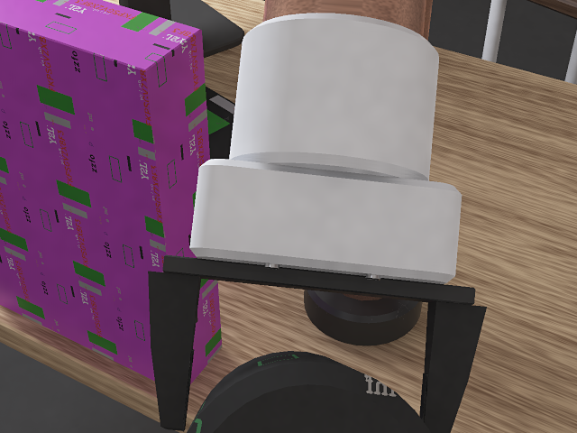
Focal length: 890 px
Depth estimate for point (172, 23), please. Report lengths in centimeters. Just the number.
55
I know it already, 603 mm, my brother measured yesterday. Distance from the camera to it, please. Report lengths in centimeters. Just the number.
60.3
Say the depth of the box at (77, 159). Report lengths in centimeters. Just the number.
64.7
